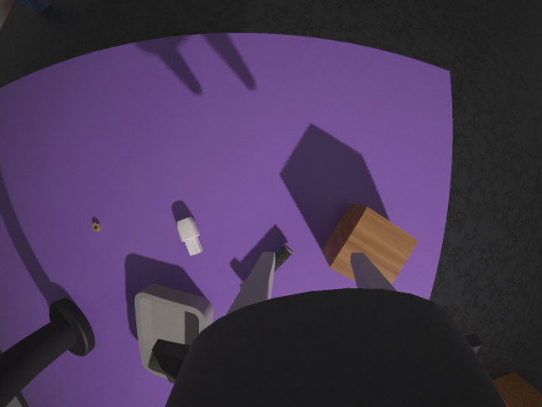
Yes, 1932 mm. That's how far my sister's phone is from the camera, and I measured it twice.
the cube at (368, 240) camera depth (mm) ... 168
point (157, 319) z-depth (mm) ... 238
